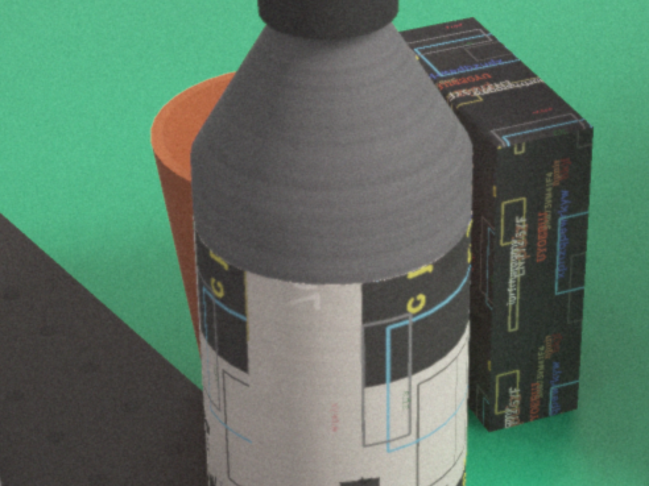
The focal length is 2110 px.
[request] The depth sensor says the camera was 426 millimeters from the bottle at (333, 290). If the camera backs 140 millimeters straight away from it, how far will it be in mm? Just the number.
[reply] 566
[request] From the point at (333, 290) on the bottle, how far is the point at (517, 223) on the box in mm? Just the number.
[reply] 88
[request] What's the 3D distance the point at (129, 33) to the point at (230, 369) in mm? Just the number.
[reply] 302
